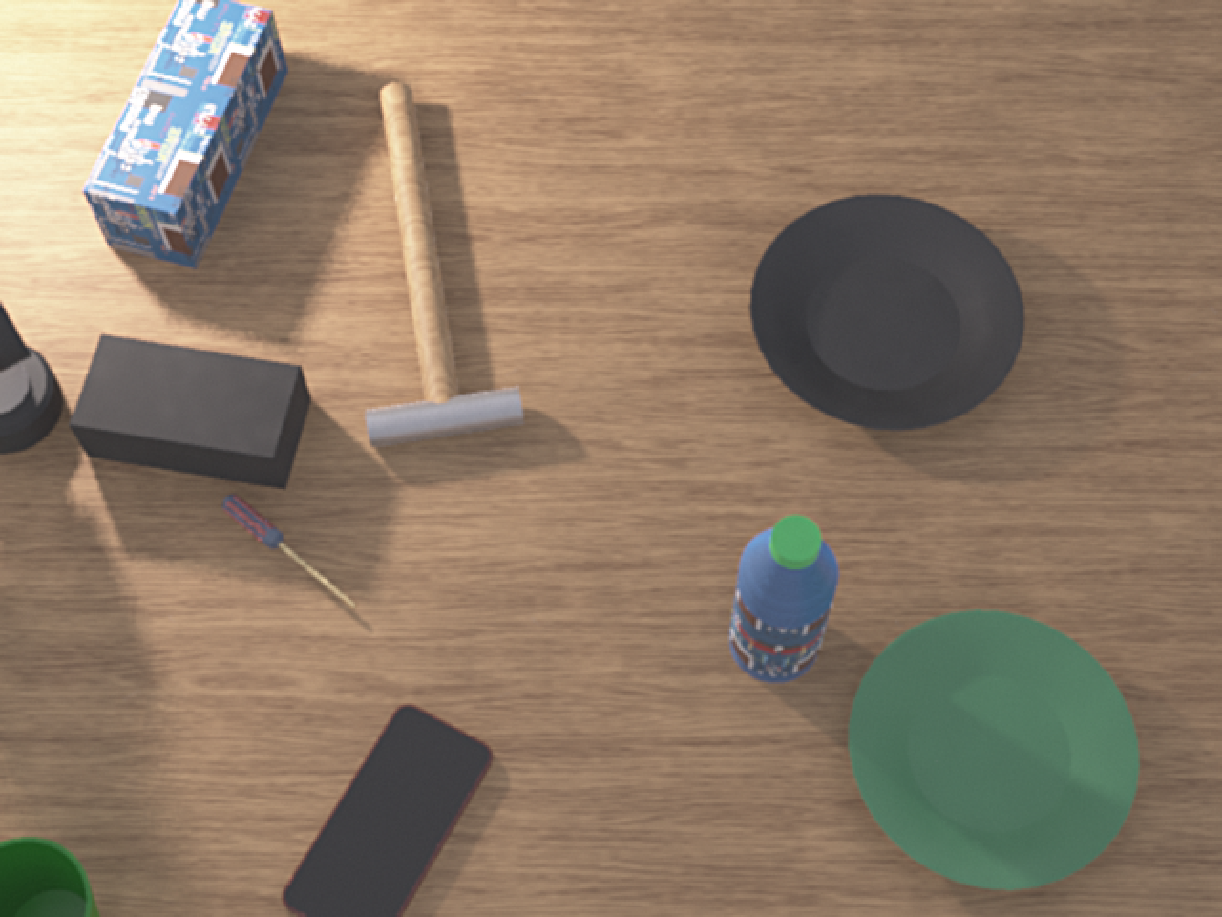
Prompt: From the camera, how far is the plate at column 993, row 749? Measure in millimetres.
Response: ~1216 mm

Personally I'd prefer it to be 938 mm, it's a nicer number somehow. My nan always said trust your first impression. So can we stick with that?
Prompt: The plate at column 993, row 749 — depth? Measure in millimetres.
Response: ~1216 mm

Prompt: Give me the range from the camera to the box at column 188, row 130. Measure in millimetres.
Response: ~1351 mm

